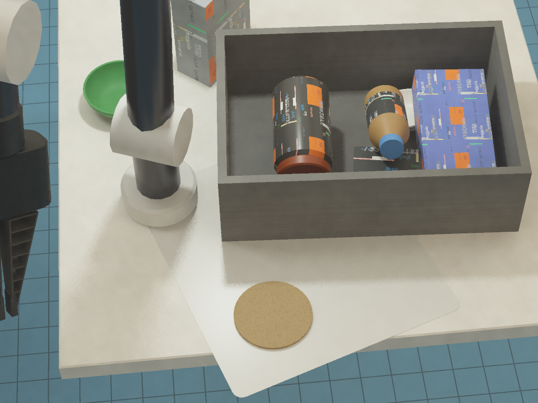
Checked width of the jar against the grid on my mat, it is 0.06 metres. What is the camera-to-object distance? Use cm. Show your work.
True span ≈ 6.0 cm (given)
Opposite edges: (273, 125), (330, 123)
Span in the image = √((330 − 273)² + (125 − 123)²) = 57 px
Focal length ≈ 1340 px
Depth = focal length × true span ÷ span in the image = 1340 × 6.0 ÷ 57 = 141.1 cm
